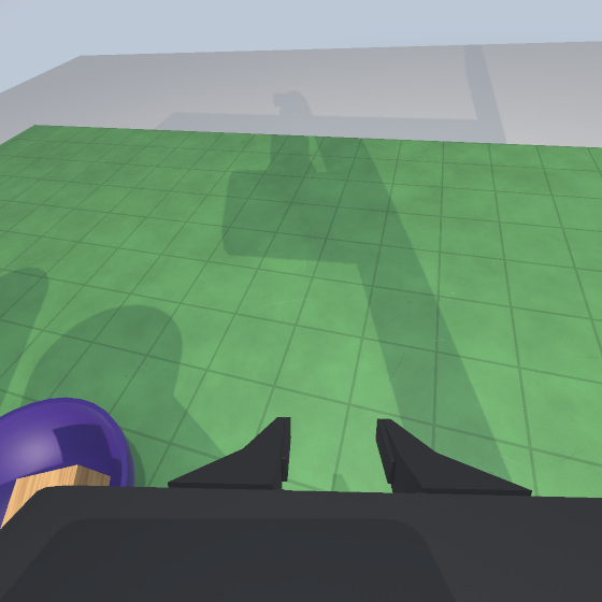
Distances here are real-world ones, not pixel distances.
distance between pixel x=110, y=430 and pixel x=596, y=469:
310 mm
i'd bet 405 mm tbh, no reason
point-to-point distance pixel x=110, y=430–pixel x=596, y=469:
310 mm
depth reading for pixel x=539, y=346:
253 mm
